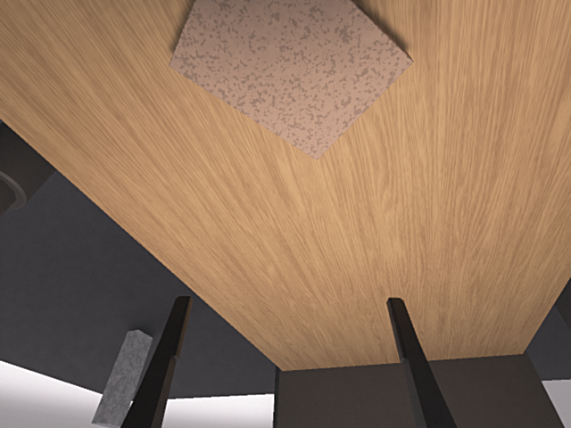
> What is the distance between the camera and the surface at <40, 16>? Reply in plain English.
The depth is 0.267 meters.
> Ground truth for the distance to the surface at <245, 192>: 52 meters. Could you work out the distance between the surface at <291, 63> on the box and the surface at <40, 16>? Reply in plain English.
It comes to 0.23 meters.
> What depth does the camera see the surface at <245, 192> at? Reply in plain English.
That 52 meters doesn't fit this picture. I'd estimate 0.414 meters.
